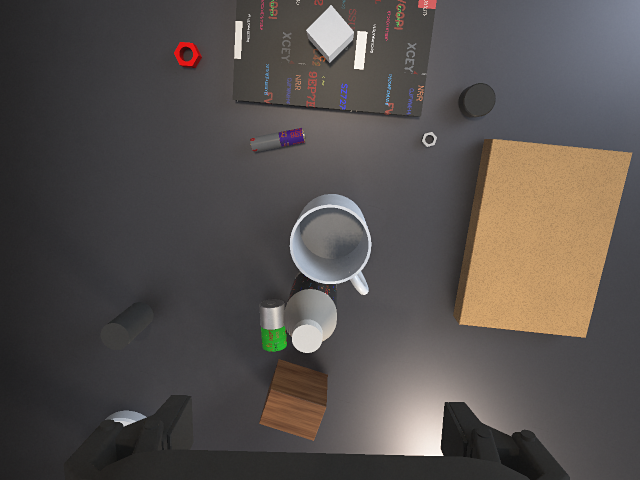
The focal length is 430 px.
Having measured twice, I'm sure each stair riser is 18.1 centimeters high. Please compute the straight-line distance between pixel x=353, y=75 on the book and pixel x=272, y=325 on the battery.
Looks like 32.4 centimeters.
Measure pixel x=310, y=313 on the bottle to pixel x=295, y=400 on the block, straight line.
Just about 15.2 centimeters.
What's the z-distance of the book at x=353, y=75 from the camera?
I'd estimate 50.4 centimeters.
